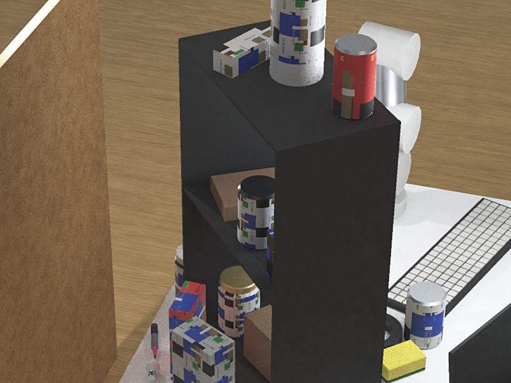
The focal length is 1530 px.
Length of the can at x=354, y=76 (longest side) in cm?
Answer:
Roughly 13 cm.
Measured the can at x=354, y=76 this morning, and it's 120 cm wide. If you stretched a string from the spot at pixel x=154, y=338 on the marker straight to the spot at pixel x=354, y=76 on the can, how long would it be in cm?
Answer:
Roughly 77 cm.
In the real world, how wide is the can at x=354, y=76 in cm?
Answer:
It looks closer to 6 cm, so I'd double-check that 120 cm.
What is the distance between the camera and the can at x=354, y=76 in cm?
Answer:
Roughly 235 cm.
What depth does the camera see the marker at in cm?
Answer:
Roughly 287 cm.
